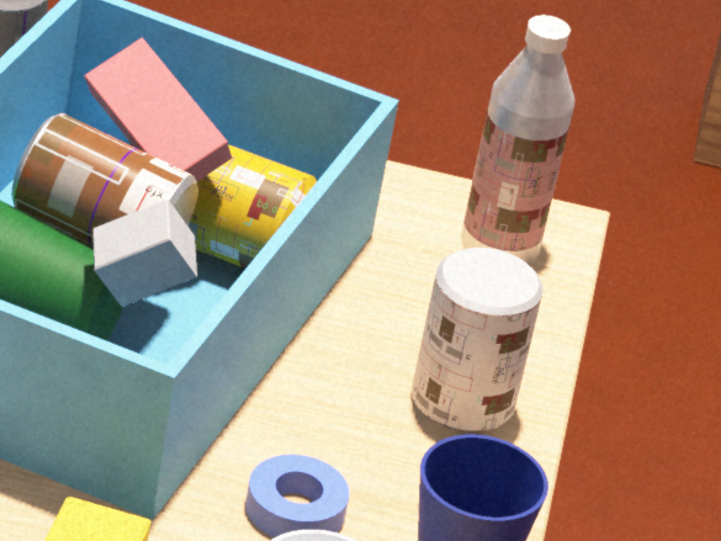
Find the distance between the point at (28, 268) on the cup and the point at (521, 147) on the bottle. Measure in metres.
about 0.38 metres

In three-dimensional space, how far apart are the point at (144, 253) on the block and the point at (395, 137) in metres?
about 1.79 metres

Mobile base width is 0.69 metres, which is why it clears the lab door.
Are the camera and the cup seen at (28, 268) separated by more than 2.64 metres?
no

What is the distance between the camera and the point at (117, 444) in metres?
about 2.01 metres

